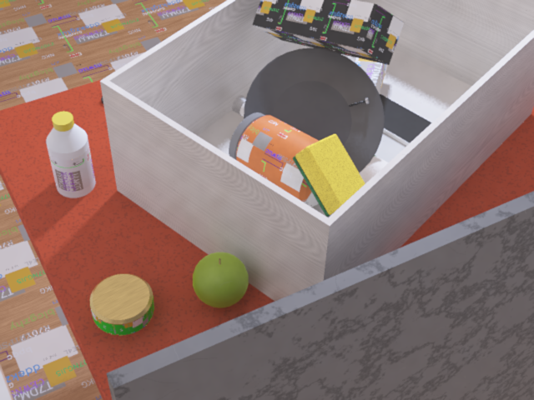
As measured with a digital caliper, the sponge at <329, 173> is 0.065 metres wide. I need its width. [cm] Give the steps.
Real span ≈ 6.5 cm (from the question)
Answer: 6.5 cm
